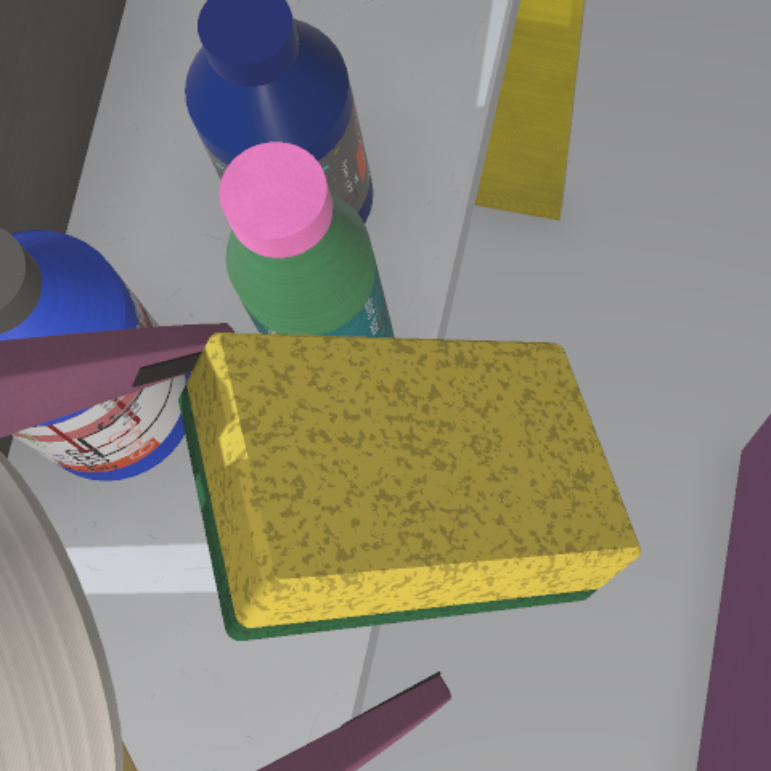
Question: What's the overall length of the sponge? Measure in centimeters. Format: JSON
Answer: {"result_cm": 9.8}

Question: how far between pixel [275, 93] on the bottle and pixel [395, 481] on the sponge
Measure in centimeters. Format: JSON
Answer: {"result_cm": 18.2}

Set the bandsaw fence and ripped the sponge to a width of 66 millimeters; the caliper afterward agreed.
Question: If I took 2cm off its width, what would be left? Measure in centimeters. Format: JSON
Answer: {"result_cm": 4.6}

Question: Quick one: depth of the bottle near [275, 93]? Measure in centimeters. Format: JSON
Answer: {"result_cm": 39.4}

